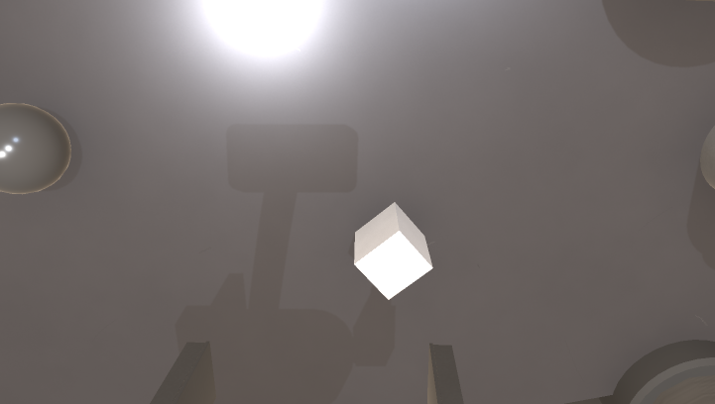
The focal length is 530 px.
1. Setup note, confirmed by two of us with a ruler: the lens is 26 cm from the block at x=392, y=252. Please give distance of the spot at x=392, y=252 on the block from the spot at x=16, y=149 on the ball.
17.7 cm.
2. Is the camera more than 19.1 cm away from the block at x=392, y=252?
Yep.
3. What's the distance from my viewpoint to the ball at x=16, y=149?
24.1 cm.
